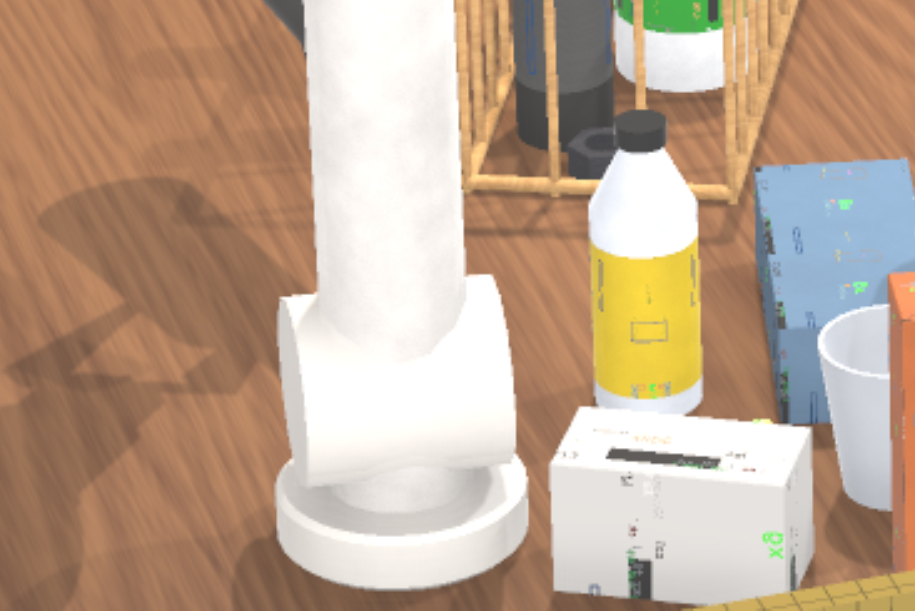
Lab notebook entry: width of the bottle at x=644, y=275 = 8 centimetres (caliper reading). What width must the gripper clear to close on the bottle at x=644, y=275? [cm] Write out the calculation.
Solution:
Physical size = 8.0 cm (from the question)
Answer: 8.0 cm
